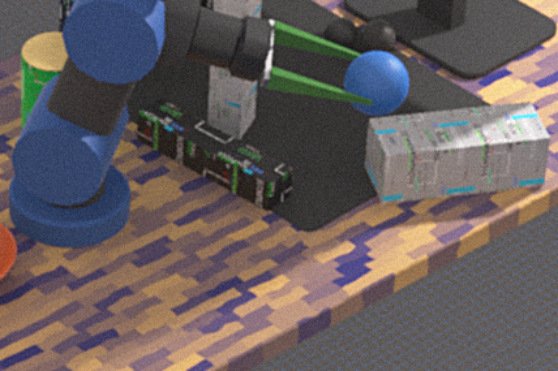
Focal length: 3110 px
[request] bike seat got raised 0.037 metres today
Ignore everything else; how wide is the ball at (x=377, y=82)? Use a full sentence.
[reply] Measured across, the ball at (x=377, y=82) comes to 0.06 metres.
